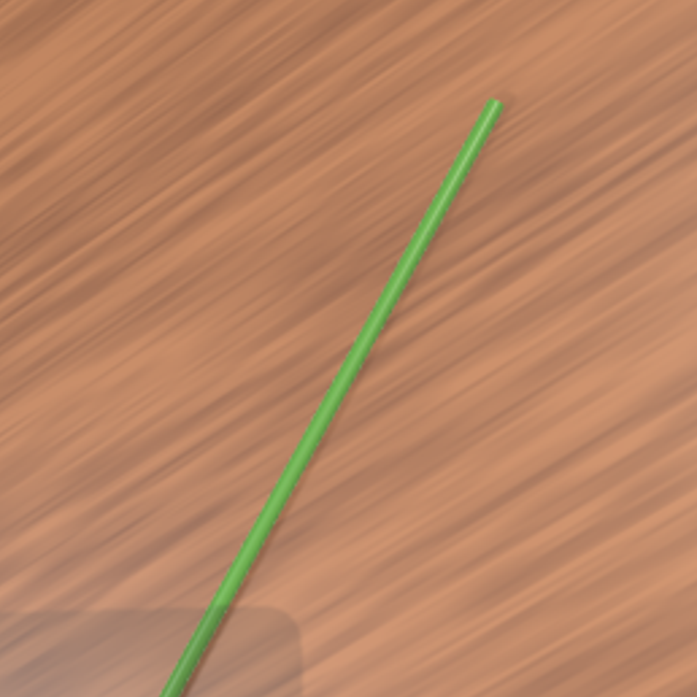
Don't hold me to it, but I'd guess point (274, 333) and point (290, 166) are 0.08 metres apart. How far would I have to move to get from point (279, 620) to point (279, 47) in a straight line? 0.11 metres.
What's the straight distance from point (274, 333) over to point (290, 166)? 0.03 metres.
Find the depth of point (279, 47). 0.21 metres.
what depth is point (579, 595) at 0.18 metres.
